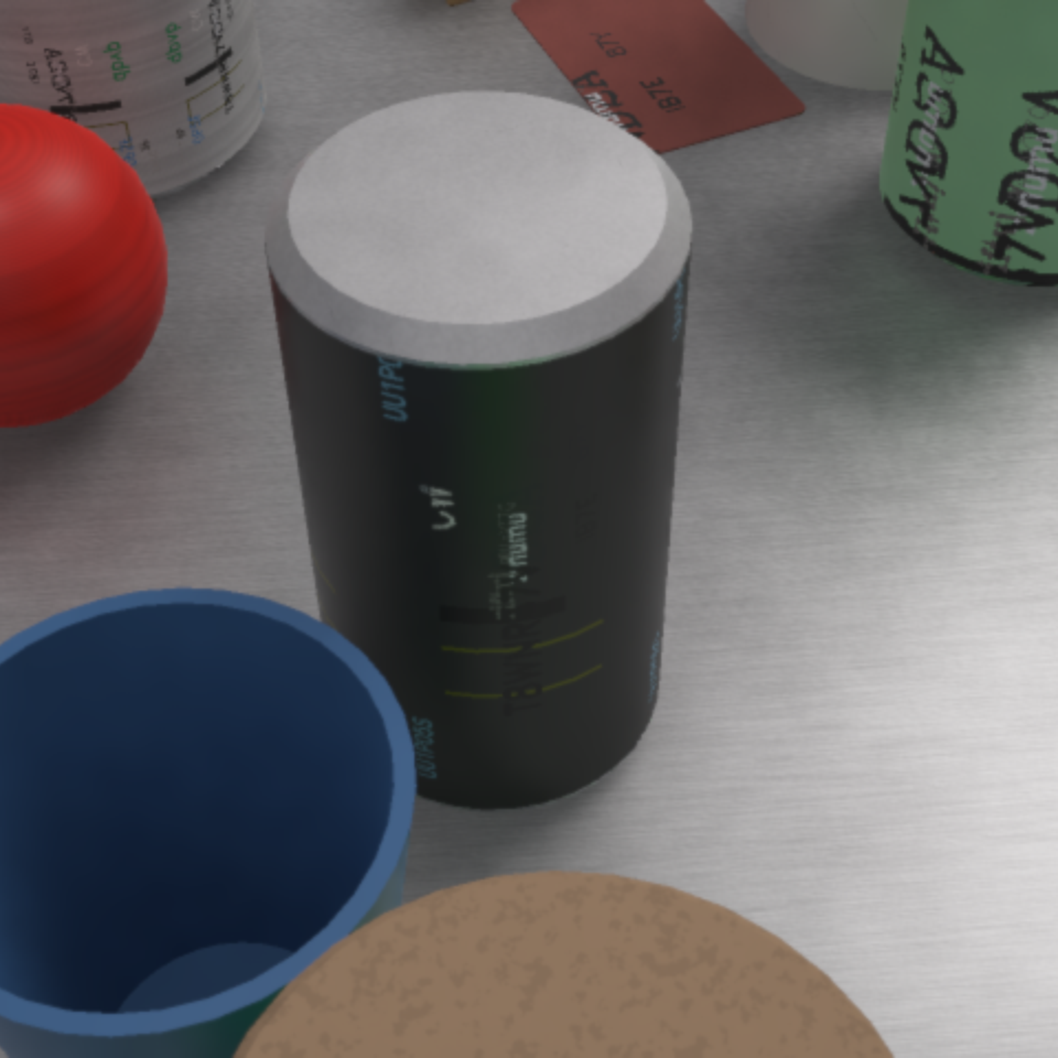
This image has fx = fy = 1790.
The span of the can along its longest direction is 131 millimeters.
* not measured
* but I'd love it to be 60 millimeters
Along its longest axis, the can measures 131 millimeters.
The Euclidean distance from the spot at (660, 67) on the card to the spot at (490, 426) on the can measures 278 millimeters.
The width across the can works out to 62 millimeters.
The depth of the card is 512 millimeters.
